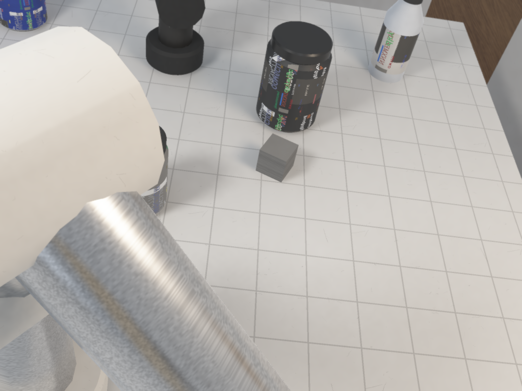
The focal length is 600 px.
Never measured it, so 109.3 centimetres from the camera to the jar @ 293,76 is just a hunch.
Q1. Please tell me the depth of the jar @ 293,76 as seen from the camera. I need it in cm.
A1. Roughly 70.1 centimetres from the viewpoint.

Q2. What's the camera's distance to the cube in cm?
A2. I'd estimate 68.7 centimetres.

